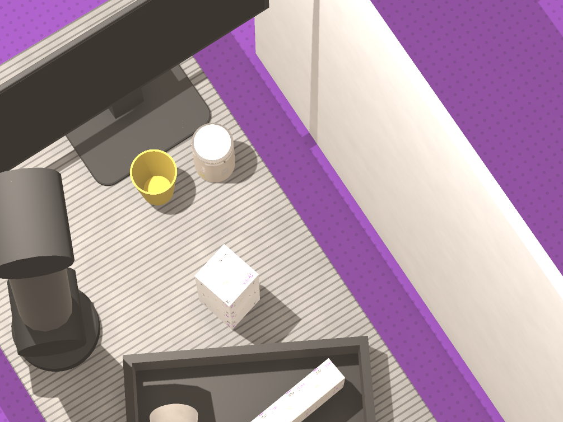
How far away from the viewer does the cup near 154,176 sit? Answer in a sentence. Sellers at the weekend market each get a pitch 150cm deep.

The depth is 301cm.

